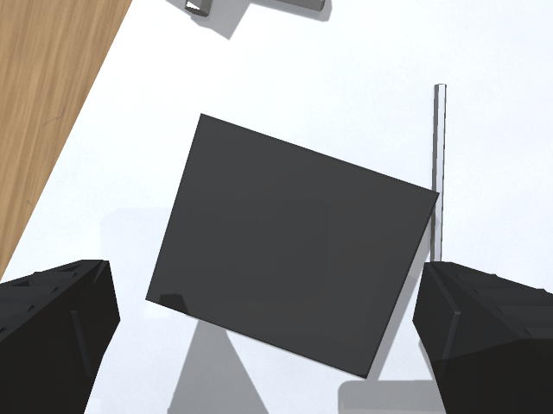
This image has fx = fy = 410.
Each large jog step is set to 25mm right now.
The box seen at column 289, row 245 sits 110mm from the camera.
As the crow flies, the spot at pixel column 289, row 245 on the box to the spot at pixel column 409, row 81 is 62mm.
